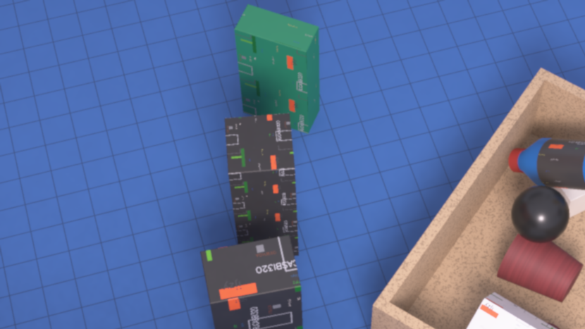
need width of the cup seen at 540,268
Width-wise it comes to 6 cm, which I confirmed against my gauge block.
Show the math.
Real span = 6.0 cm (as stated)
So the width is 6.0 cm.
